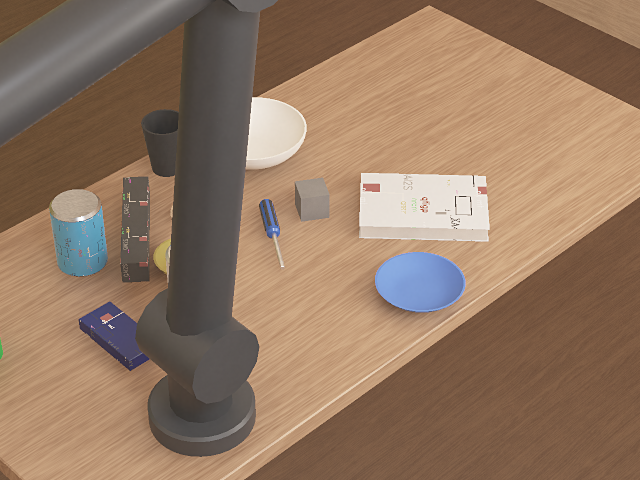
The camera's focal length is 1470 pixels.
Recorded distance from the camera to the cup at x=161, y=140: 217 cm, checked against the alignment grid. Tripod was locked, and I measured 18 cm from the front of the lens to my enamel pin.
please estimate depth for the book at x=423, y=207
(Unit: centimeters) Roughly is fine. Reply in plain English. That's 213 cm.
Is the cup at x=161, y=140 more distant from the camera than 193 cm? Yep
